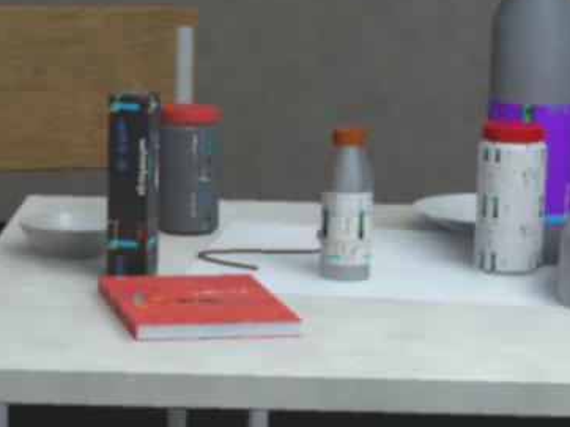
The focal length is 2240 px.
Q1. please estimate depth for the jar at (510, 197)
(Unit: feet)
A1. I'd say 6.8 feet.

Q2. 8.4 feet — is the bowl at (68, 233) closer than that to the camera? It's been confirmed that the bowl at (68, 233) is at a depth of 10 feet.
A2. No.

